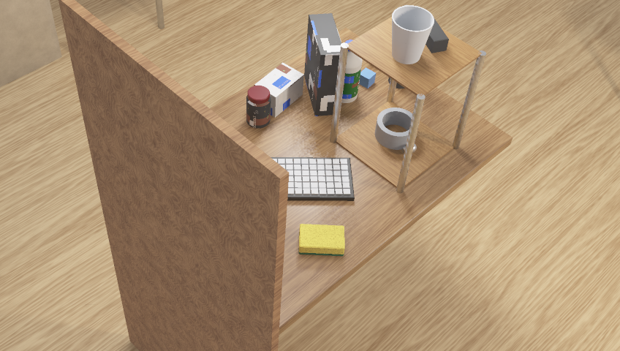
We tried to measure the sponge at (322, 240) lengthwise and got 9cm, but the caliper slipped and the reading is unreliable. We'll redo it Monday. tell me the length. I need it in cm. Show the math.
Distance from the camera ≈ 176.3 cm
Opposite edges: (299, 239), (344, 241)
Apparent size = sqrt((344 - 299)^2 + (241 - 239)^2) = 45 px
Focal length ≈ 800 px
Actual size = distance from the camera * apparent size / focal length = 176.3 * 45 / 800 = 9.9 cm
